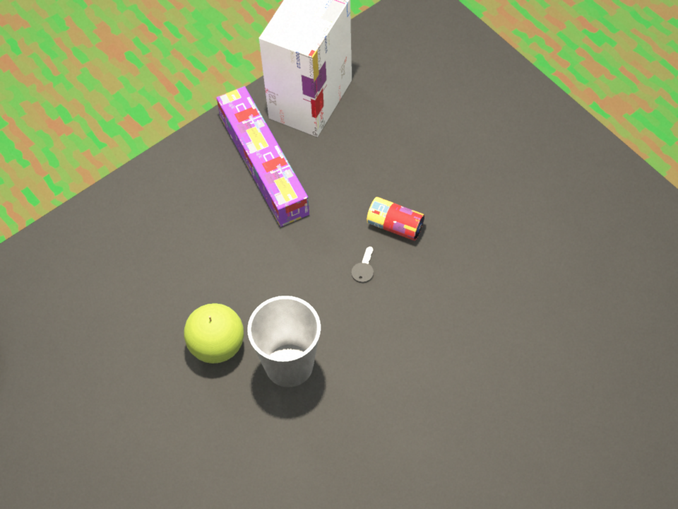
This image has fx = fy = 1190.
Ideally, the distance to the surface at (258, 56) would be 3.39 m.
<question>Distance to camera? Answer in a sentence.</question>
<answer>The z-distance from the camera to the surface at (258, 56) is 2.55 m.</answer>
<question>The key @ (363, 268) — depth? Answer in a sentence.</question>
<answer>Relative to the camera, the key @ (363, 268) sits at a depth of 1.39 m.</answer>
